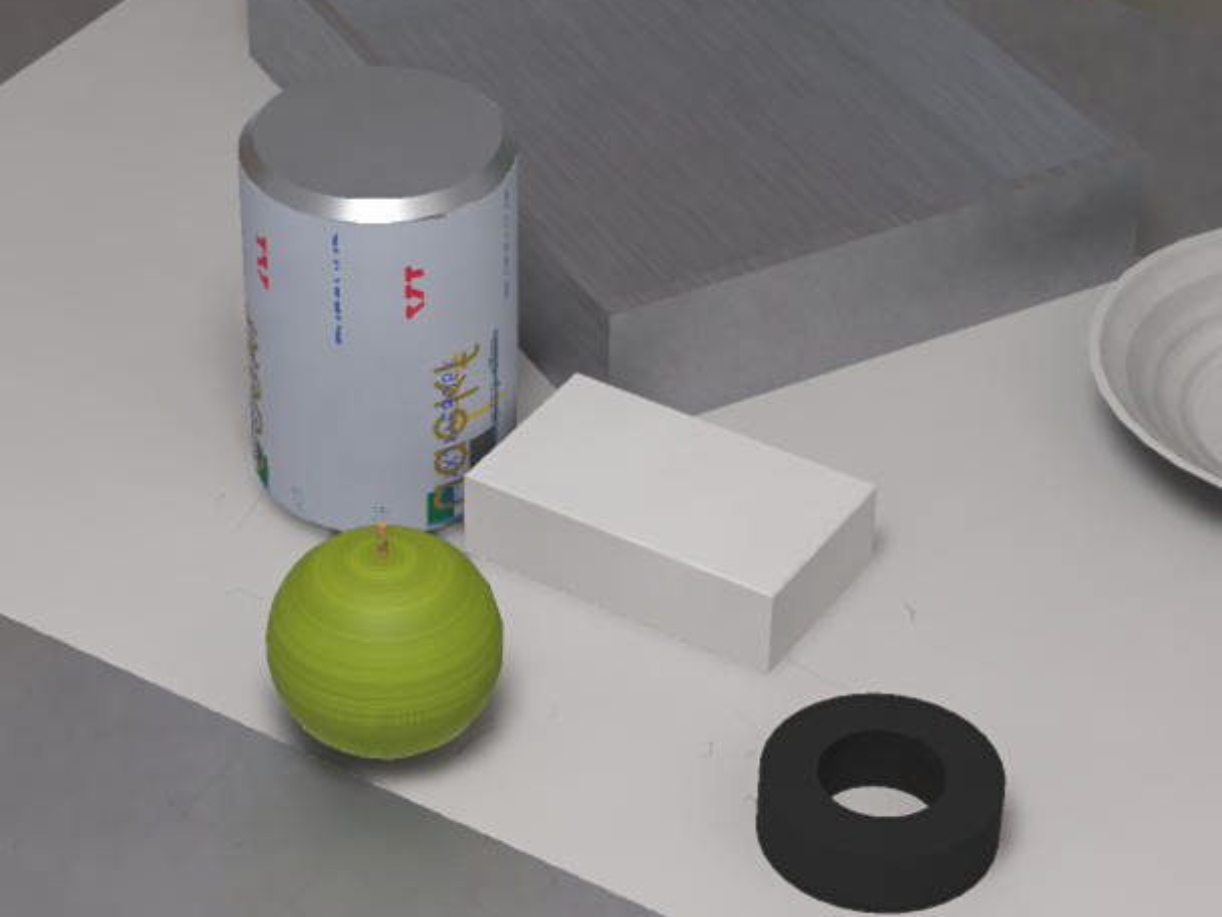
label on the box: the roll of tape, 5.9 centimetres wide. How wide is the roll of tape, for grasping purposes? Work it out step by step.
True size ~ 5.9 cm (your figure)
So the width is 5.9 cm.
